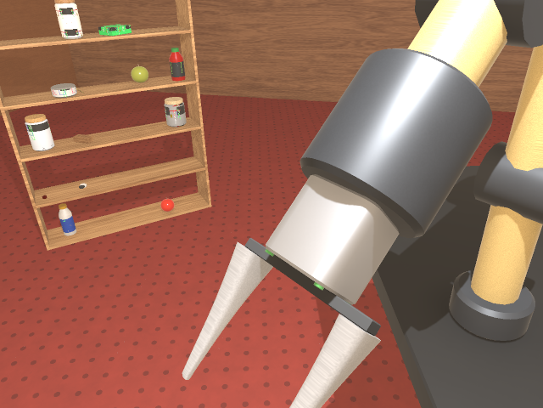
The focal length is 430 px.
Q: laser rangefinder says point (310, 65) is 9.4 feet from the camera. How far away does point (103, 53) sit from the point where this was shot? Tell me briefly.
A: The camera is separated from point (103, 53) by 10.8 feet.
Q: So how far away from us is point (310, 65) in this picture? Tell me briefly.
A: The depth of point (310, 65) is 9.4 feet.
